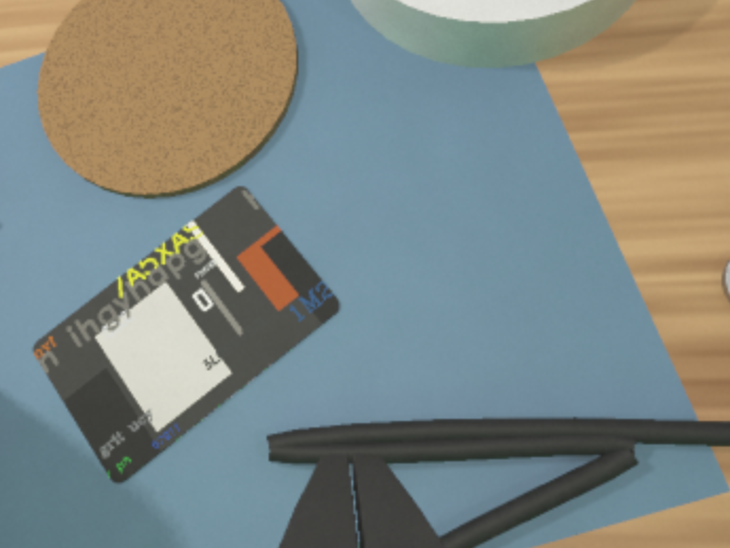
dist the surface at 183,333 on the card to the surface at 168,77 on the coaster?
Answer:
About 9cm, straight-line.
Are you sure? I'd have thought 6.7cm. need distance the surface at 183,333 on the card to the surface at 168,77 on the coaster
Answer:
Close to 9cm.
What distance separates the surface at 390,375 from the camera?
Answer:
Close to 20.5cm.
